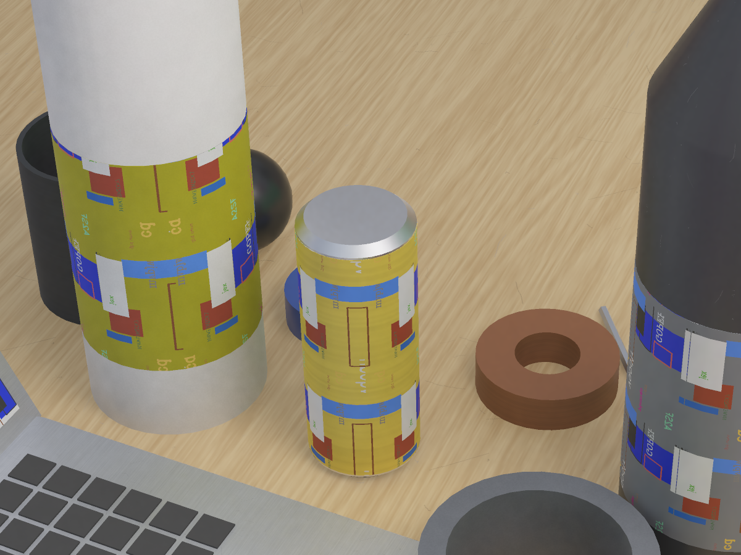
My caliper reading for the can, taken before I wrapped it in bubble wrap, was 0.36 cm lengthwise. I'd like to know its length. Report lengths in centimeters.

0.36 cm can't be right. It looks like about 13.9 cm.

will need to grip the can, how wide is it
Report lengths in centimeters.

5.2 cm

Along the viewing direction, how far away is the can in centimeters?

81.4 cm

